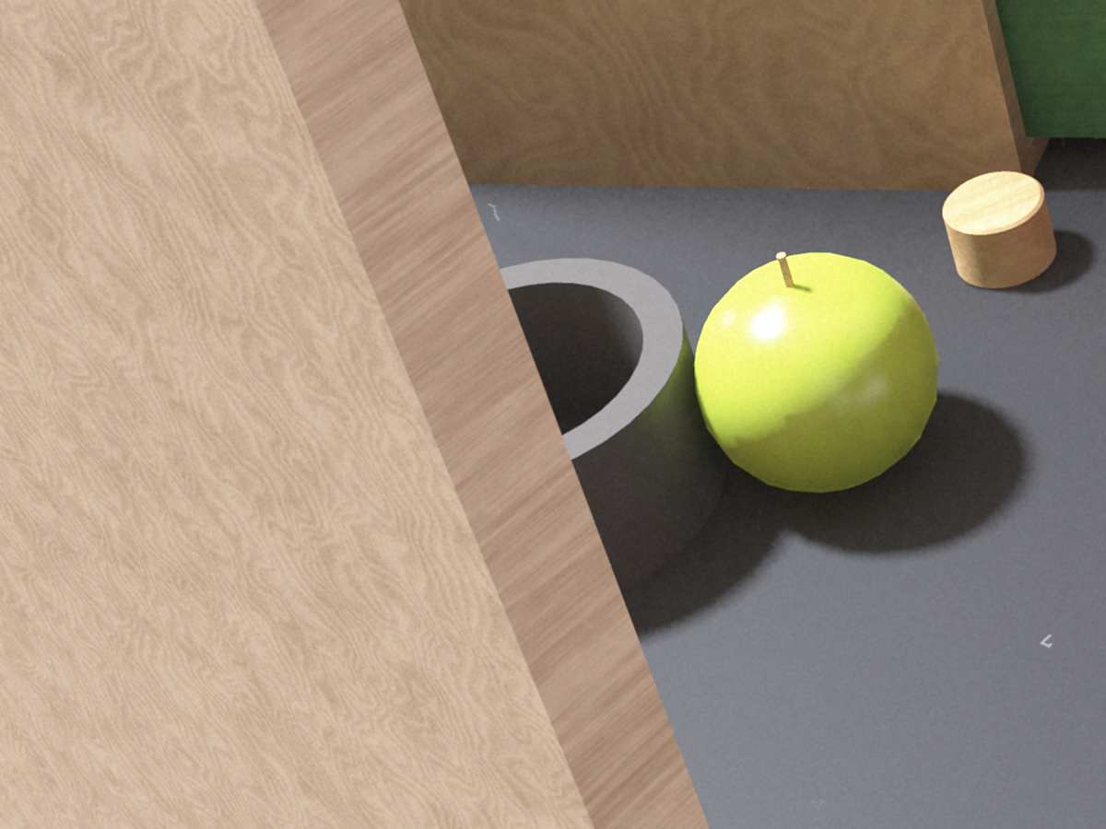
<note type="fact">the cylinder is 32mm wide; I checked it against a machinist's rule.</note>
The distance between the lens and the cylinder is 919mm.
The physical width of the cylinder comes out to 32mm.
